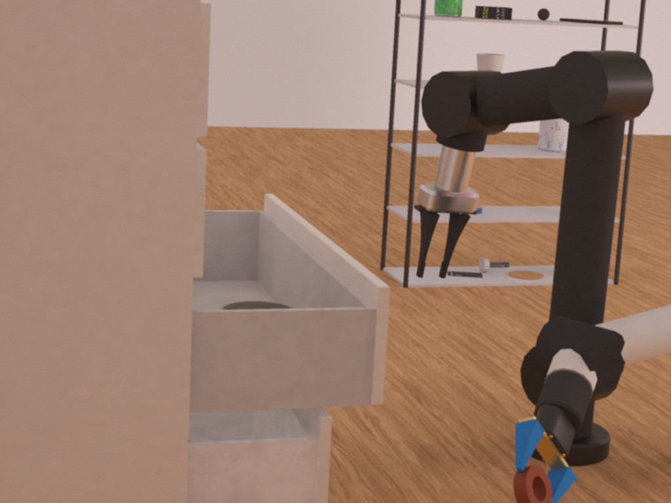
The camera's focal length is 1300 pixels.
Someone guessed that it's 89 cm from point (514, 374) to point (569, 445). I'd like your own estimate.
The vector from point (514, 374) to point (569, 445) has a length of 71 cm.
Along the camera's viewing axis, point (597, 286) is 194 cm out.
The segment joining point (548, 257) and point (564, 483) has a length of 184 cm.
